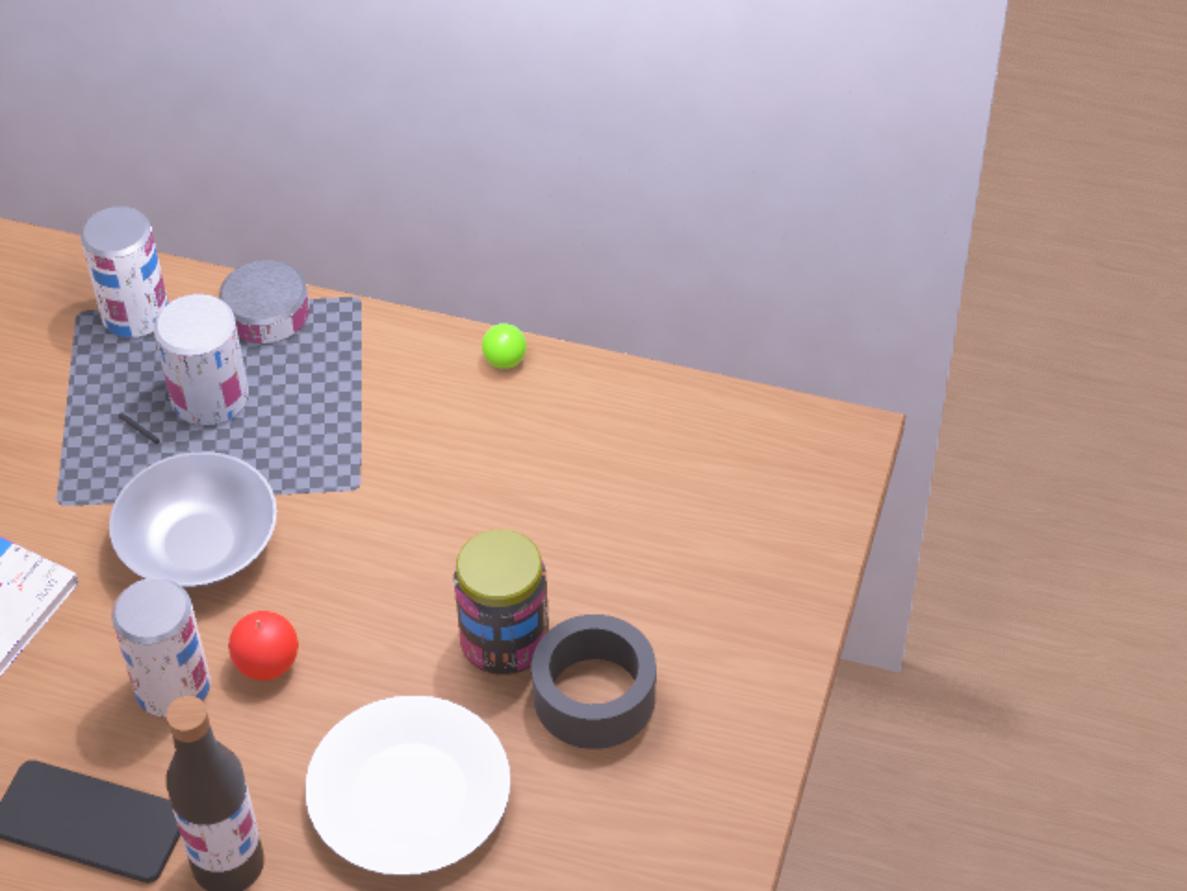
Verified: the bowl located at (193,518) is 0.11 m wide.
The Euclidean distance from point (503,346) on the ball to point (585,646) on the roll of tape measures 0.25 m.
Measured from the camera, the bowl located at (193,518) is 1.62 m away.
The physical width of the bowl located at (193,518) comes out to 0.11 m.
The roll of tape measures 0.08 m across.
